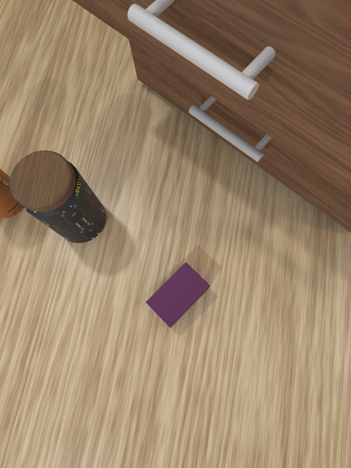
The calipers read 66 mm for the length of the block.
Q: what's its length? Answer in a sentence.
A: It's 66 mm long.
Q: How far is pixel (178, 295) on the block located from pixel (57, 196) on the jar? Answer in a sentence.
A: I get 171 mm.
